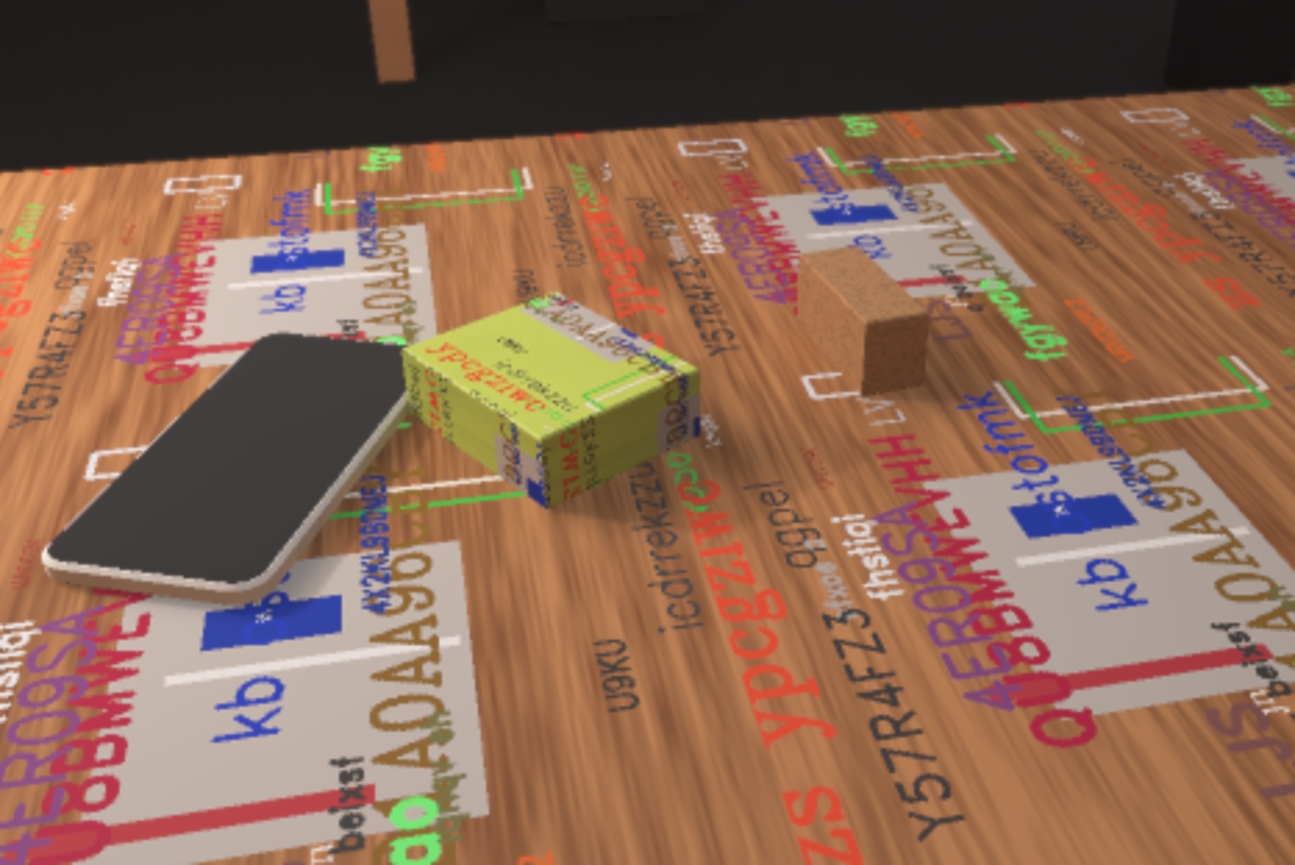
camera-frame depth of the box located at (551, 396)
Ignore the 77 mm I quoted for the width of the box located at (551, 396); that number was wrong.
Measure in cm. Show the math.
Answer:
True size ≈ 8.5 cm
Edge pixels: (447, 438), (671, 355)
Apparent size = √((671 − 447)² + (438 − 355)²) = 239 px
Focal length ≈ 1440 px
Depth = focal length × true size ÷ apparent size = 1440 × 8.5 ÷ 239 = 51.2 cm
